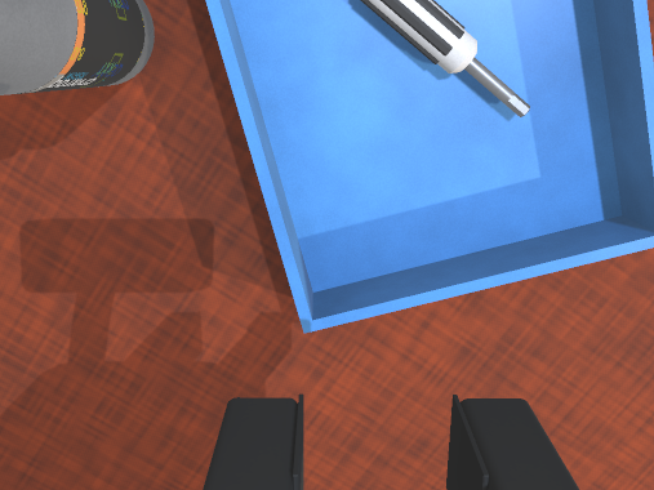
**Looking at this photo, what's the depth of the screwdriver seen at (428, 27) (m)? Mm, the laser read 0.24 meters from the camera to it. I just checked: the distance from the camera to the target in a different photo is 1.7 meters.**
The camera is 0.24 meters from the screwdriver seen at (428, 27).

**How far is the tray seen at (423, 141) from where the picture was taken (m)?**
0.272 meters from the camera.

